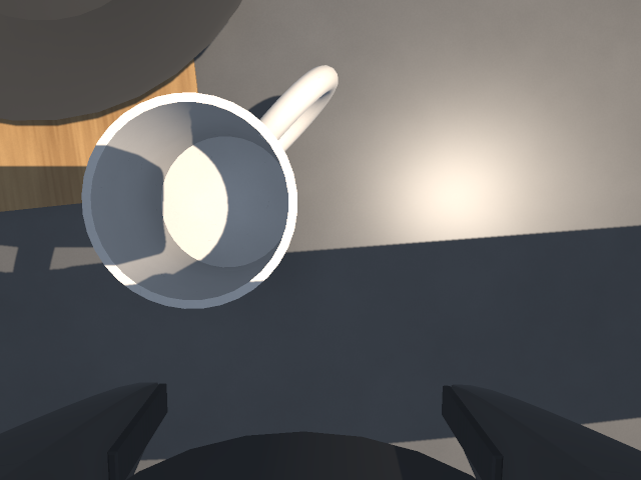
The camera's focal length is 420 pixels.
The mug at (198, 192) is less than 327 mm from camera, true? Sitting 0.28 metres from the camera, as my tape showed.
yes
